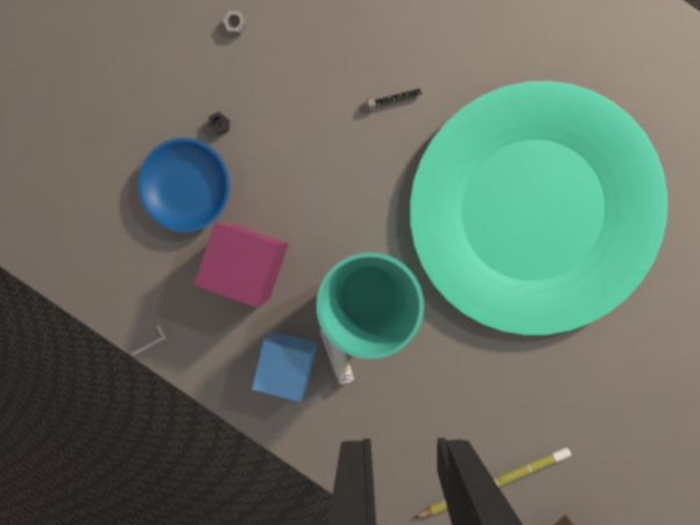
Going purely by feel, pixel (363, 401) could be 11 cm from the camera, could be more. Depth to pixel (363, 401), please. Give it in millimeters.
418
